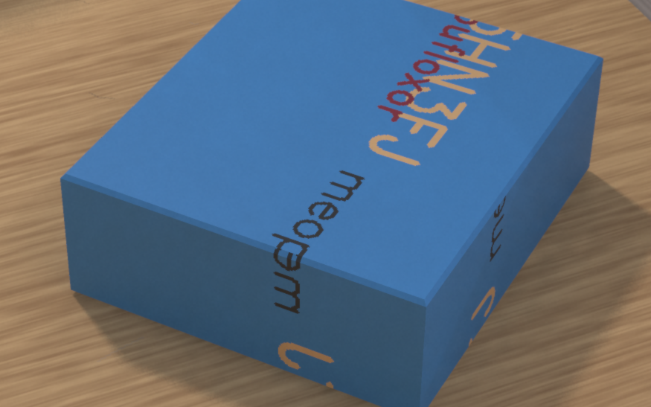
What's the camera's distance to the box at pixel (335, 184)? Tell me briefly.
Close to 13.6 inches.
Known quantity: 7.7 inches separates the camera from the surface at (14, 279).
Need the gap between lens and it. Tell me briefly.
That's 7.7 inches.
